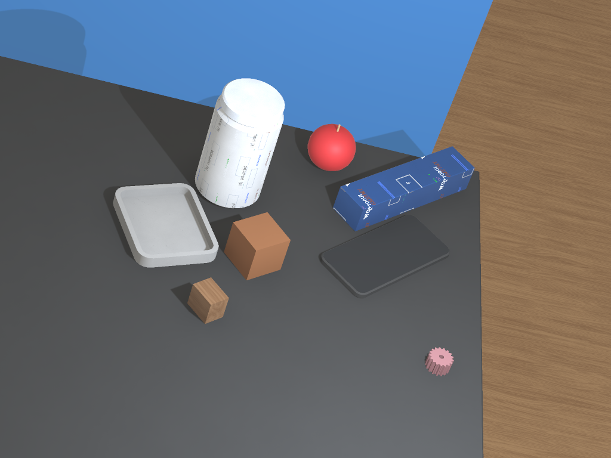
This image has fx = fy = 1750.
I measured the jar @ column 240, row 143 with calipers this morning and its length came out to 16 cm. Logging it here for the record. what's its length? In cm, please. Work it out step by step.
True size = 16.0 cm (as stated)
No estimate is needed, so the answer is 16.0 cm.
